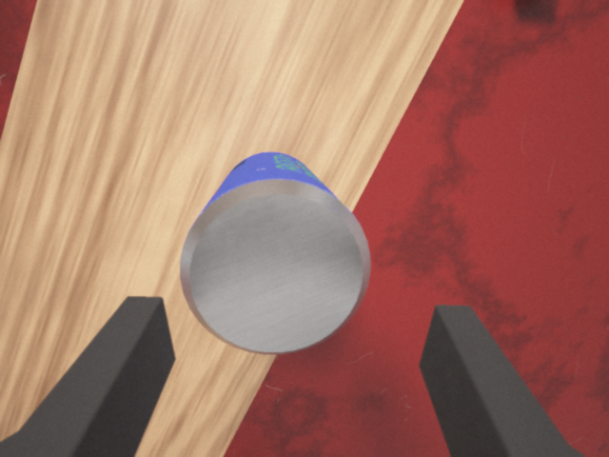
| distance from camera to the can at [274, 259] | 11 cm. |
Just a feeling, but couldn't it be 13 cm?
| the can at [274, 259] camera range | 11 cm. |
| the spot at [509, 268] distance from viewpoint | 27 cm. |
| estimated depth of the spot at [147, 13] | 19 cm. |
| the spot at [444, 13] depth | 21 cm. |
